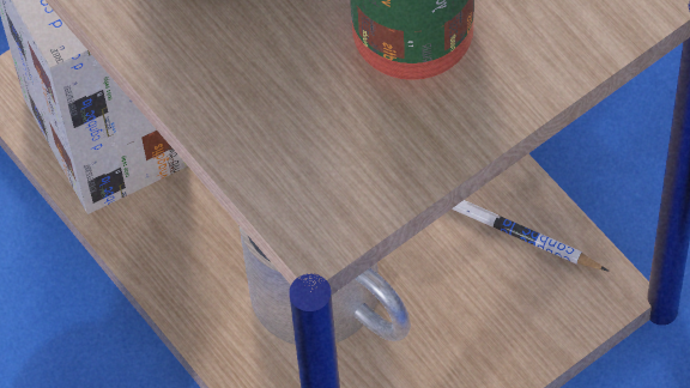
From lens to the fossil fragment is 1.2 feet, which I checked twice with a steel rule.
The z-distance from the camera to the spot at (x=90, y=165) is 5 feet.
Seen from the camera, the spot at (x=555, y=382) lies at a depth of 5 feet.
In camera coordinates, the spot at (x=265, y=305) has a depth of 4.9 feet.
